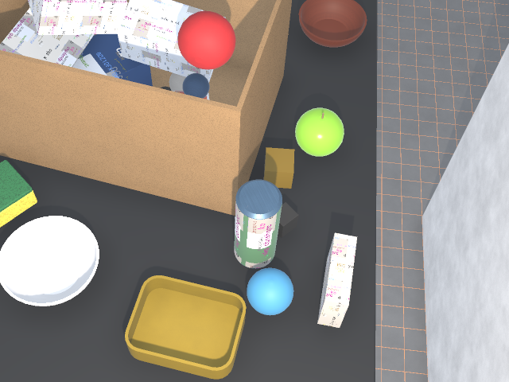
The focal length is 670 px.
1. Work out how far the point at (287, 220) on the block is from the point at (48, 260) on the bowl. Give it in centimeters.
Around 30.7 cm
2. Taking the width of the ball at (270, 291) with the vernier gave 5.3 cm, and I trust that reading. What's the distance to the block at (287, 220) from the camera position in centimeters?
Around 83.5 cm
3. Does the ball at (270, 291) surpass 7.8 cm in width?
No
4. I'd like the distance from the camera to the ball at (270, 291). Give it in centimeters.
Around 75.9 cm
